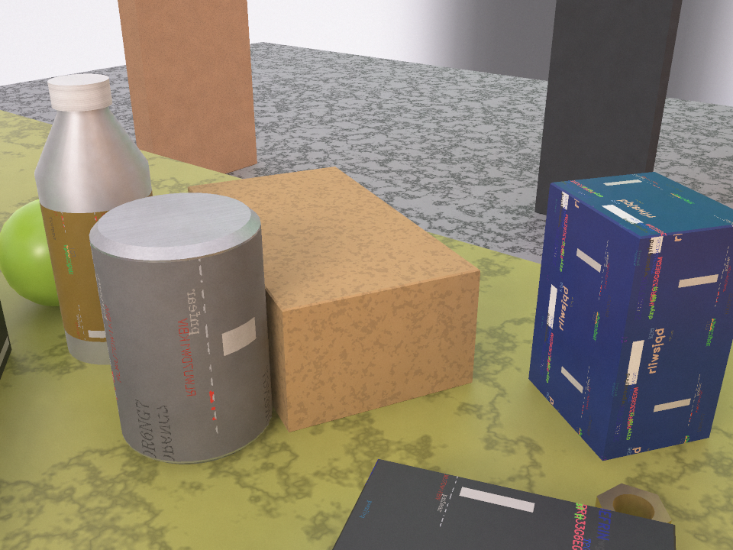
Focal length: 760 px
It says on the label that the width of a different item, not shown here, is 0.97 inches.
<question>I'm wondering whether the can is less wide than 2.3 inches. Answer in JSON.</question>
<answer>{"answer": false}</answer>
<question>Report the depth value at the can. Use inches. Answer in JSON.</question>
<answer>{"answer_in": 12.5}</answer>
